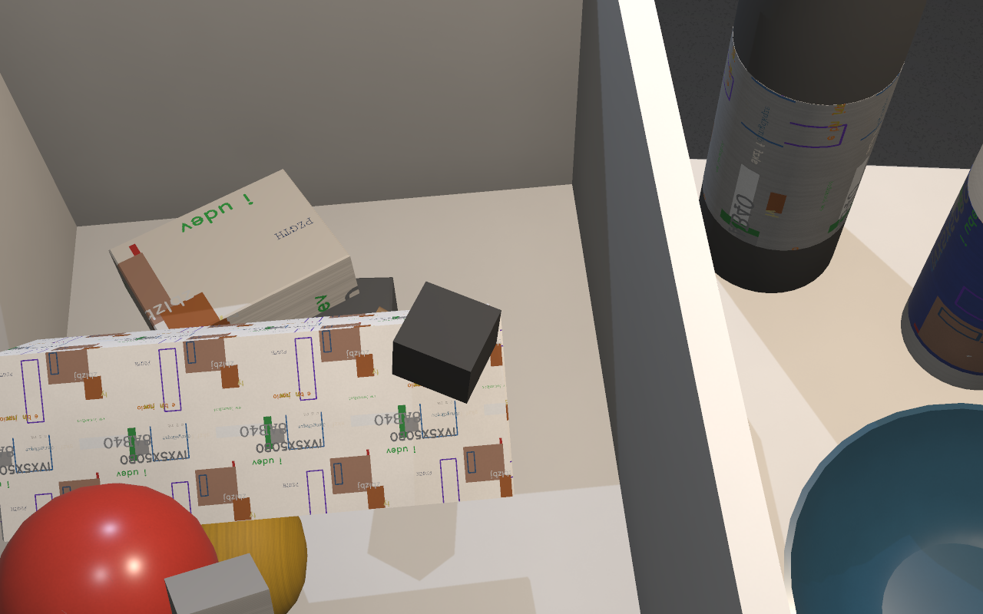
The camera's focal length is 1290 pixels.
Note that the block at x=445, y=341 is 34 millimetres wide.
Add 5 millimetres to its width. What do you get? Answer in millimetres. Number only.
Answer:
39
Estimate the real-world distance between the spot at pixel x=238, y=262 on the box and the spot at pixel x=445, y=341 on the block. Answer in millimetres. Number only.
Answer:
172
